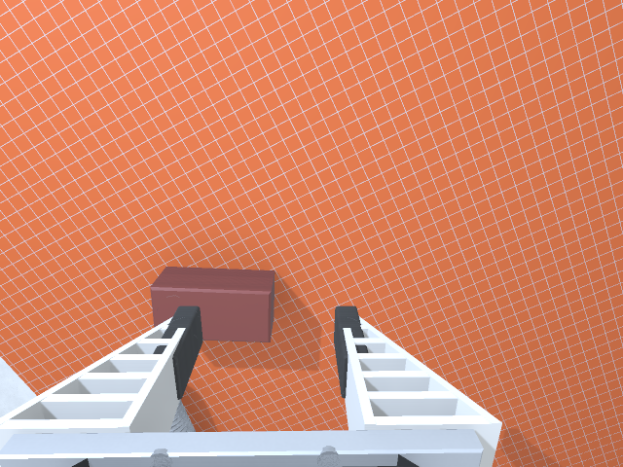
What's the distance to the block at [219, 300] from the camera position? around 21.9 cm
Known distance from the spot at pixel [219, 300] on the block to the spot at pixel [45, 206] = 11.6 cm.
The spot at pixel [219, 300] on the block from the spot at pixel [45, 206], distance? 11.6 cm
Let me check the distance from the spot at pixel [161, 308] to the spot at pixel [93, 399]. around 13.1 cm
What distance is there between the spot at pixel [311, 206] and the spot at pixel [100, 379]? around 15.1 cm
